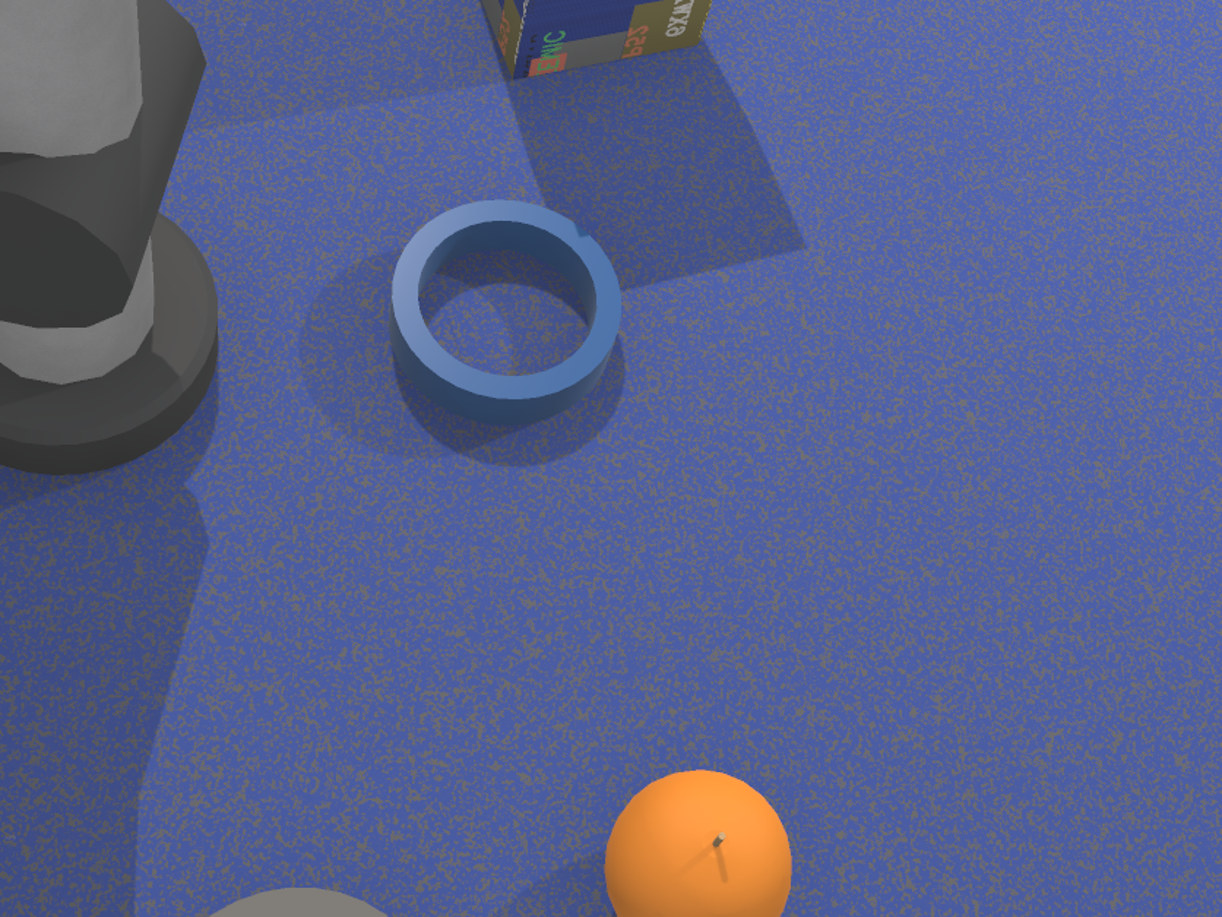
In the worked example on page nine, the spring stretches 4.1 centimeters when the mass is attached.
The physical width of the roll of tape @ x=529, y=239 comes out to 9.6 centimeters.
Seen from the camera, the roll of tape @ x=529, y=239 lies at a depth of 86.1 centimeters.
